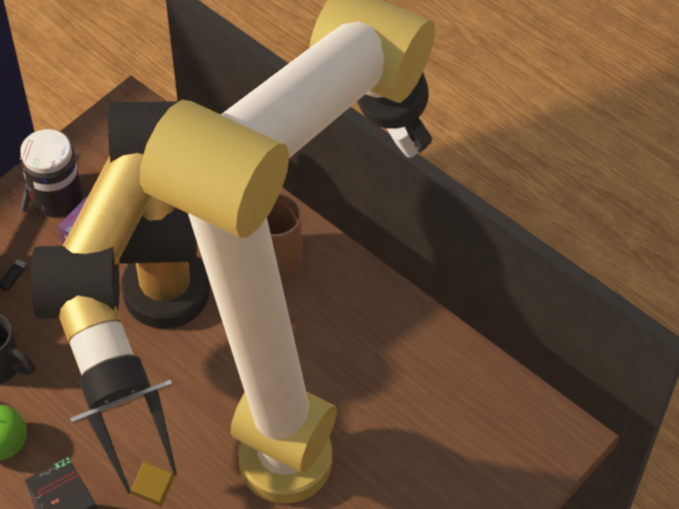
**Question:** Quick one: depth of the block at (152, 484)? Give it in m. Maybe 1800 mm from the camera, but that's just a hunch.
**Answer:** 1.97

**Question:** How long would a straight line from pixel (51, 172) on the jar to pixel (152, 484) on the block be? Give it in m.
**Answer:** 0.52

